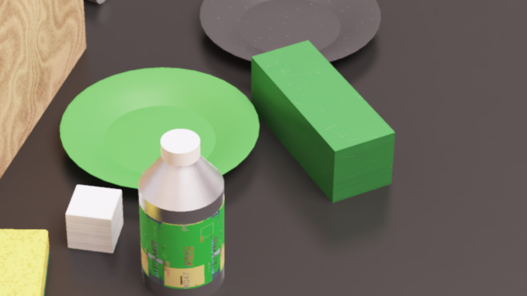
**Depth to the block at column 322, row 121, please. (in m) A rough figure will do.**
The camera is 1.5 meters from the block at column 322, row 121.

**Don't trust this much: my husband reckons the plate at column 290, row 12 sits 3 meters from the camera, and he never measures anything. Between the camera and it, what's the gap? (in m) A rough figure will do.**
I'd say 1.7 meters.

